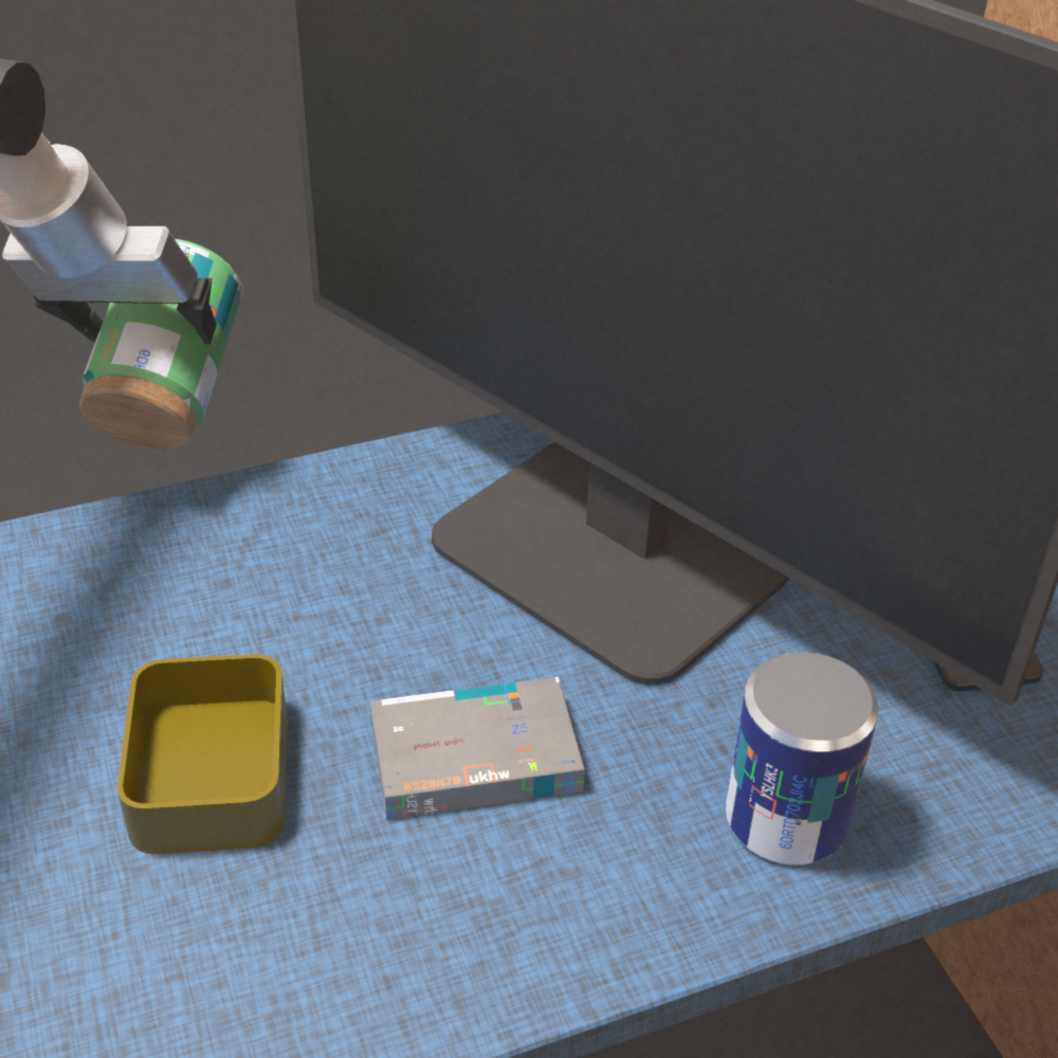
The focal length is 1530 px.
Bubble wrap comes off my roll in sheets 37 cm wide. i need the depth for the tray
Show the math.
Real span: about 9.7 cm
Edges: (120, 758), (286, 749)
Span in pixels = sqrt((286 - 120)^2 + (758 - 749)^2) = 166 px
Distance = focal length * real span / span in pixels = 1530 * 9.7 / 166 = 89.4 cm
